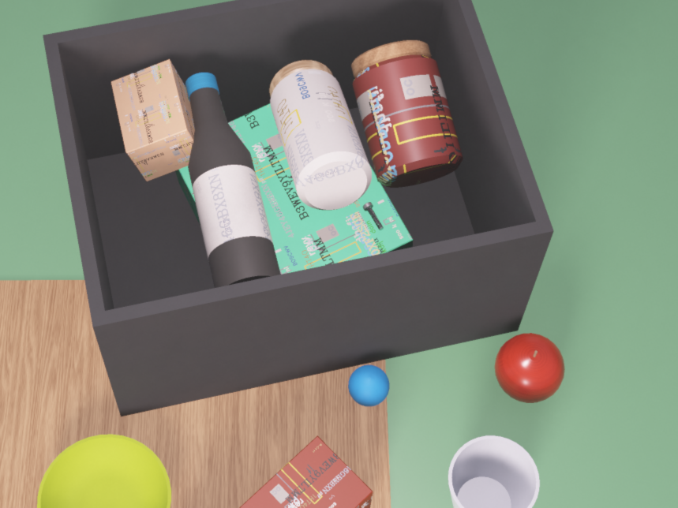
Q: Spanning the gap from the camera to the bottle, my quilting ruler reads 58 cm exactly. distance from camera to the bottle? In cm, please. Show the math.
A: Distance from the camera = 58.0 cm, as given
There's nothing to calculate: the depth is 58.0 cm.
